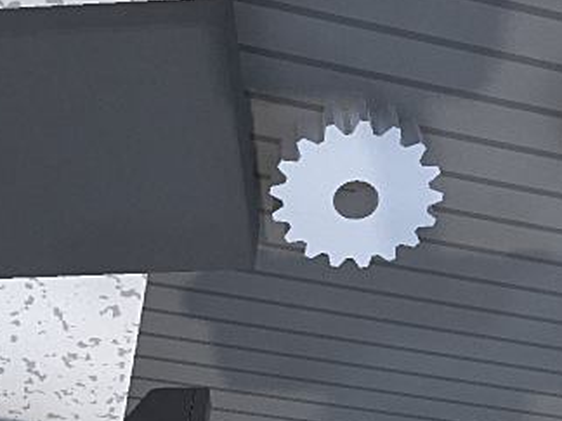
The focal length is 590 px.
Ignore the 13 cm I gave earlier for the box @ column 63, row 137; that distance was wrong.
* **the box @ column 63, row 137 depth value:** 12.7 cm
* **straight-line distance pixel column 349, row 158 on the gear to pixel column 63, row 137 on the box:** 6.2 cm
